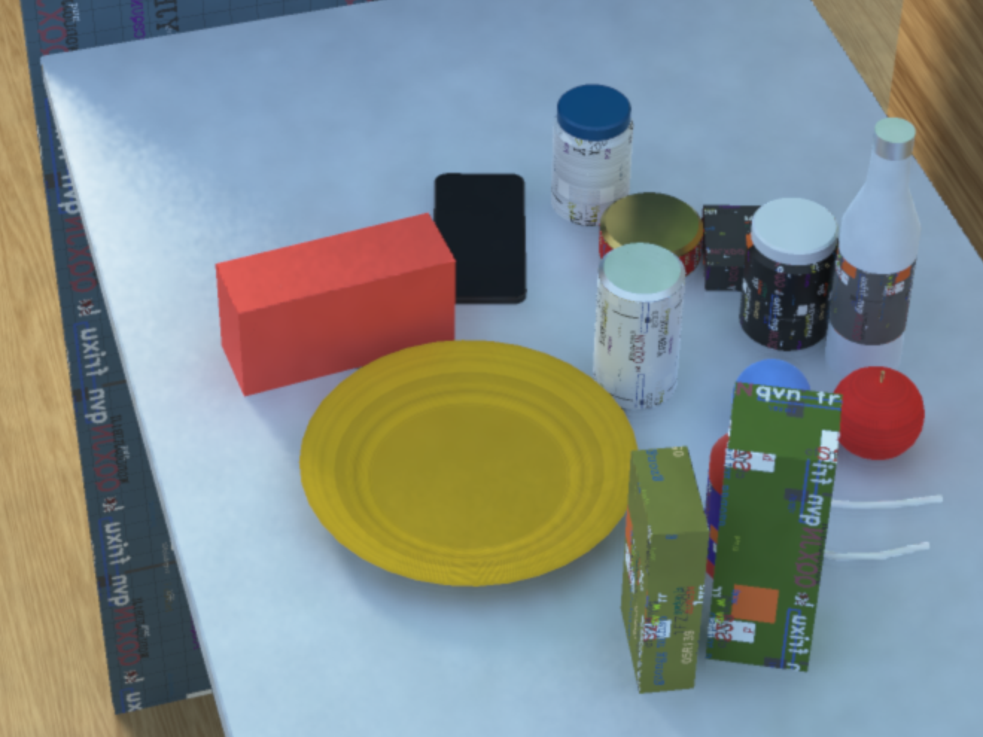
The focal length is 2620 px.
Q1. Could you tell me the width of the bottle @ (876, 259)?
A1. 0.06 meters.

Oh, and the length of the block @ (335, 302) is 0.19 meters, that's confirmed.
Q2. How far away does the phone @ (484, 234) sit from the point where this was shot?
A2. 2.22 meters.

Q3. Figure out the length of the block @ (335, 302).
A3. 0.19 meters.

